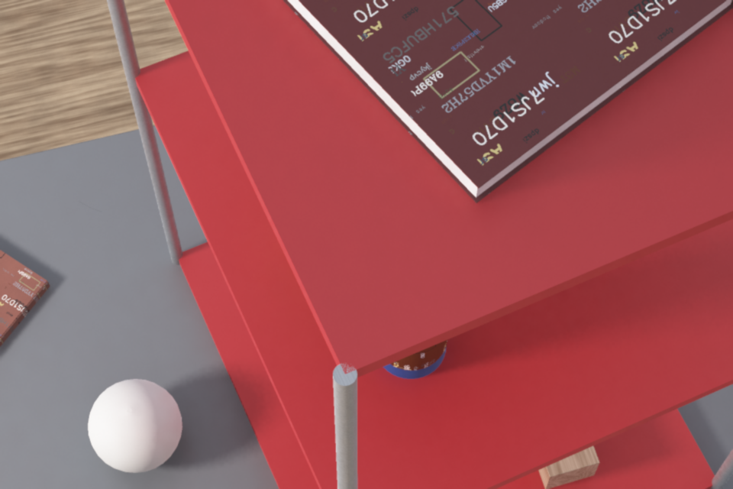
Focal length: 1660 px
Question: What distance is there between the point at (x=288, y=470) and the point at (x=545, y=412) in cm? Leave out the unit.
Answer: 34

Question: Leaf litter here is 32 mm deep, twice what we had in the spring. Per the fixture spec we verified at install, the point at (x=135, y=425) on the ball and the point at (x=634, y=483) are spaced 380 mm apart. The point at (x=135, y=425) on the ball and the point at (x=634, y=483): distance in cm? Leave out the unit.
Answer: 38

